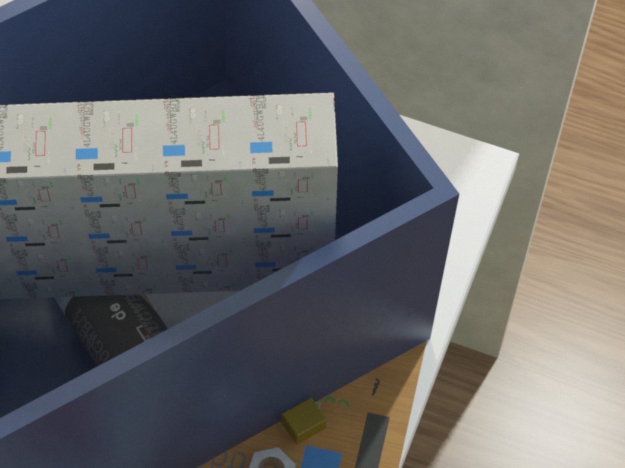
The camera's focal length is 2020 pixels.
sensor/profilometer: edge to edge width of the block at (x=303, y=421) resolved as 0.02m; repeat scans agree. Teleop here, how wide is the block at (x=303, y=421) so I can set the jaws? 0.02m
